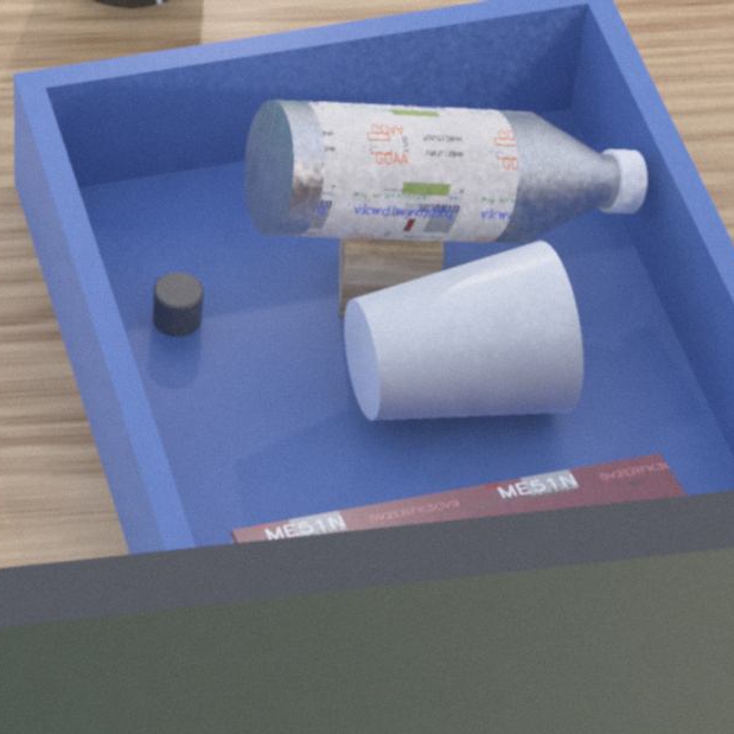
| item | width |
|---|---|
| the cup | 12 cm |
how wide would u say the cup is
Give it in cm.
12 cm

